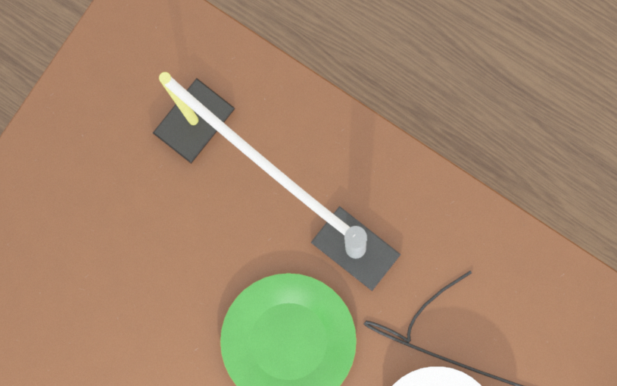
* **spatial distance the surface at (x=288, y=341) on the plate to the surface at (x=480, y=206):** 1.1 ft.
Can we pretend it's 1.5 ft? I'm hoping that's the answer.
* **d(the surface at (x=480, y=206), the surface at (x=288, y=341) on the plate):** 1.1 ft.
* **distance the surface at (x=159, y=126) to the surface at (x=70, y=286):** 0.8 ft.
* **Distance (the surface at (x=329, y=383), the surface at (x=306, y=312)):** 0.3 ft.
